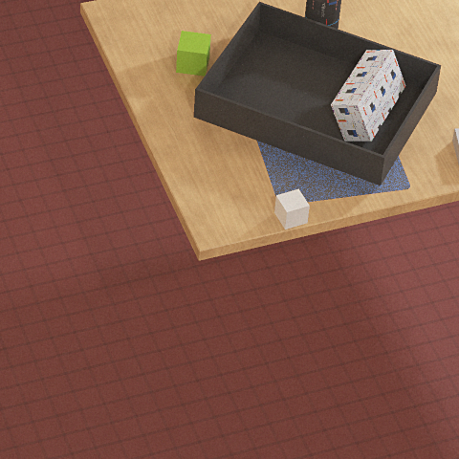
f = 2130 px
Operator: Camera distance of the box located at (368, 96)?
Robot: It's 4.13 meters away.
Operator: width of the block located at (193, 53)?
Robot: Roughly 0.06 meters.
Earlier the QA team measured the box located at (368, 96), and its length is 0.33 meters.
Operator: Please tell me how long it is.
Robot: It's 0.33 meters long.
